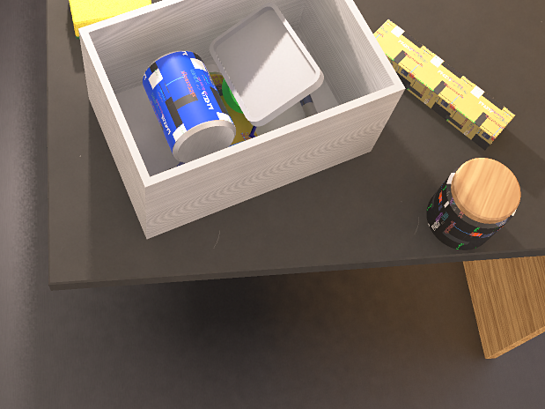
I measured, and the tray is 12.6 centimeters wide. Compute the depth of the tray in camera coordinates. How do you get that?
True size = 12.6 cm, as given
Opposite edges: (230, 87), (299, 40)
Size in pixels = sqrt((299 - 230)^2 + (87 - 40)^2) = 83 px
Focal length ≈ 870 px
Distance = focal length * true size / size in pixels = 870 * 12.6 / 83 = 132.1 cm
